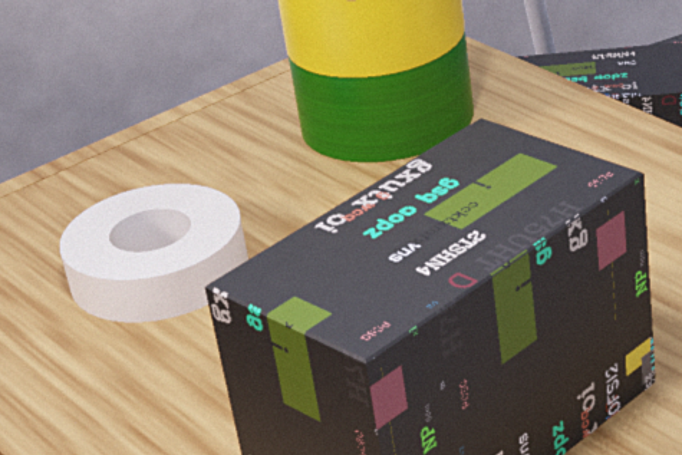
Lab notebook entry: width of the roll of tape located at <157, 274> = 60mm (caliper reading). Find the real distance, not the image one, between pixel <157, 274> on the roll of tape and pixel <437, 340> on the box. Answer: Around 166mm
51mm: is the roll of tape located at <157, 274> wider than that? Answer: Yes
